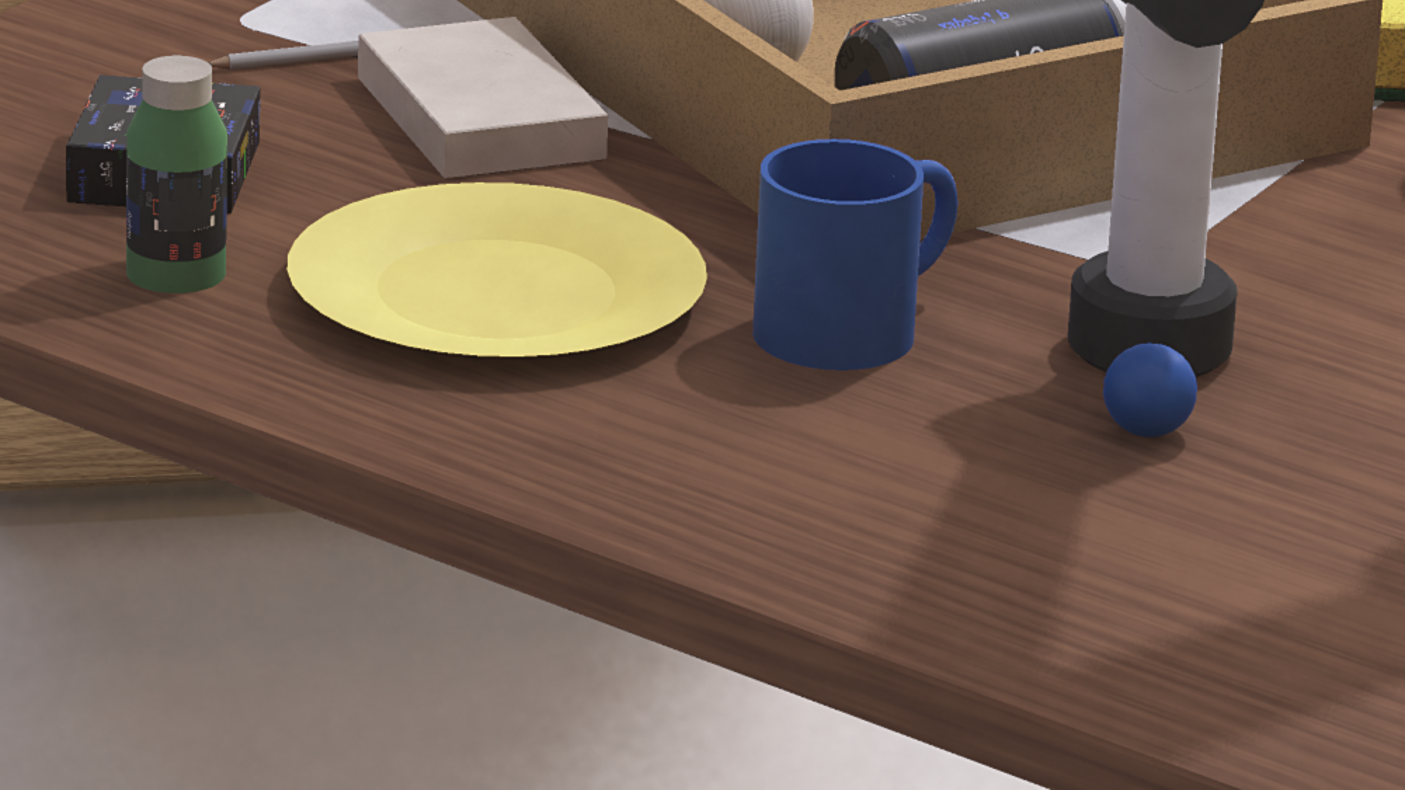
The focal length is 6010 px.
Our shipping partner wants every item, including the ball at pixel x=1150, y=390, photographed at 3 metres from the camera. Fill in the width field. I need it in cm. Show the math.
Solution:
Distance ≈ 249.9 cm
Opposite edges: (1103, 390), (1196, 390)
Size in the image = 1196 - 1103 = 93 px
Real size = distance × size in the image / focal length = 249.9 × 93 / 6010 = 3.9 cm
